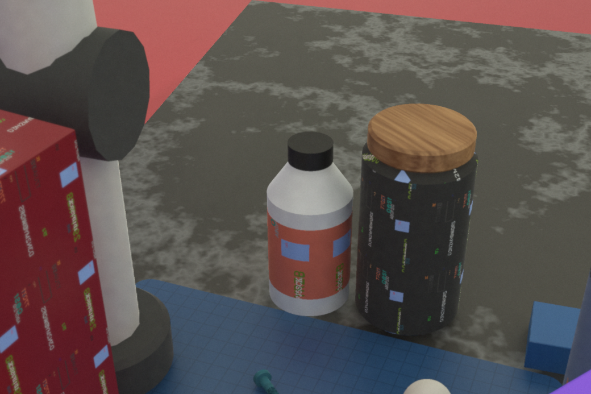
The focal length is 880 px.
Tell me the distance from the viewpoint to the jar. Maybe 54.3 cm.
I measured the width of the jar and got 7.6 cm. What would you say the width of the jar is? 7.6 cm wide.
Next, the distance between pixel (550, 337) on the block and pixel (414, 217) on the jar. Straight line: 13.3 cm.
